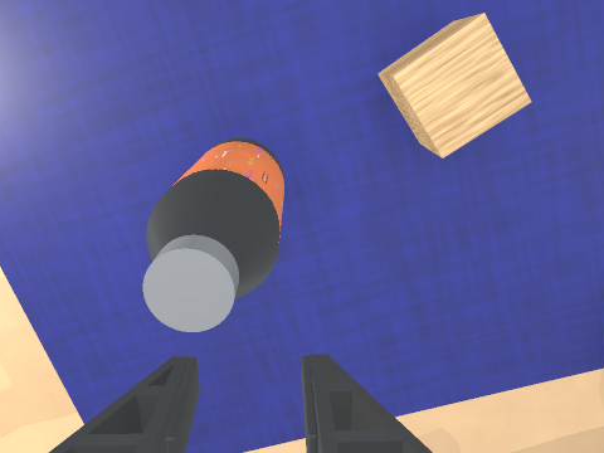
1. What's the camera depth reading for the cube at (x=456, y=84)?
240 mm.
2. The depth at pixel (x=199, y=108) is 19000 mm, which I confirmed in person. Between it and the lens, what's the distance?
Roughly 289 mm. The 19000 mm figure must have the wrong number or unit.
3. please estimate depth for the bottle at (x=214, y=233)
172 mm.
